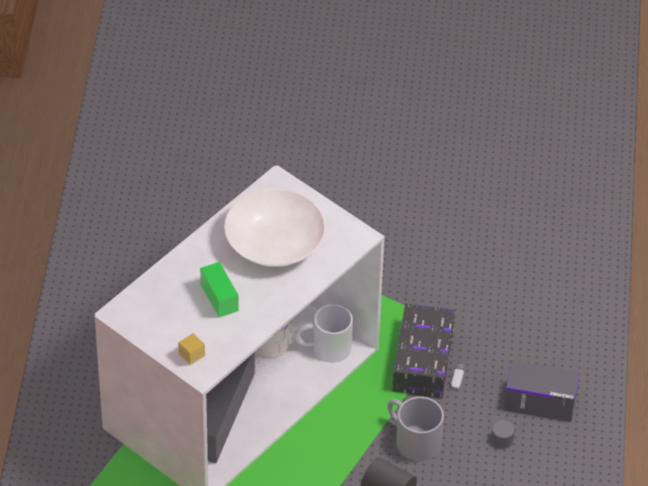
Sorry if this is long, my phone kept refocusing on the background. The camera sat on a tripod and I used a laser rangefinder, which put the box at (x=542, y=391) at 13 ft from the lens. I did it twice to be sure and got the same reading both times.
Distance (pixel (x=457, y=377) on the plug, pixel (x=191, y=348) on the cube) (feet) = 1.6
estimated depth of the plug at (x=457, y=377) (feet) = 13.2
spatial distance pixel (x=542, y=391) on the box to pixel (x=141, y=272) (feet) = 2.1
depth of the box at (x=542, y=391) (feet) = 13
